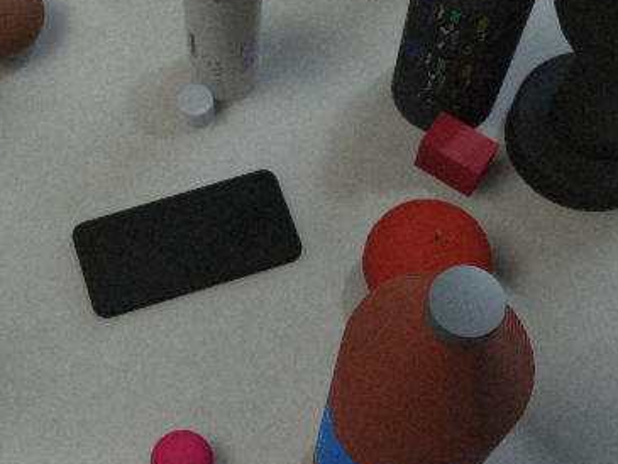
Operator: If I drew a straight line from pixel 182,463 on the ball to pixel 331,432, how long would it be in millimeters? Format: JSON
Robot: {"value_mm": 135}
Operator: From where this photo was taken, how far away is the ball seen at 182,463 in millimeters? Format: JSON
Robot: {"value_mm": 707}
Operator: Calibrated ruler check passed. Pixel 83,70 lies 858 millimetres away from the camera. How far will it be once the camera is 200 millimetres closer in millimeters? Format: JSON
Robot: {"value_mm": 658}
